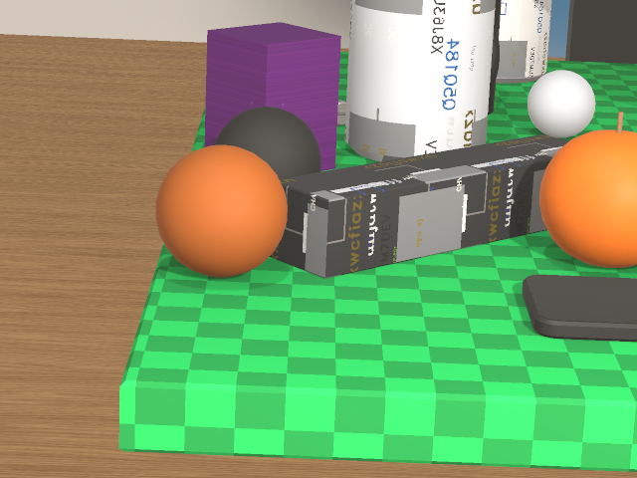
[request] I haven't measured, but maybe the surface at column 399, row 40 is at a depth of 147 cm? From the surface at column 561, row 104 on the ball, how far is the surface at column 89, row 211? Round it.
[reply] 252 cm
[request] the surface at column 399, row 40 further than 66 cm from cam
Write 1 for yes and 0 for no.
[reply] 1
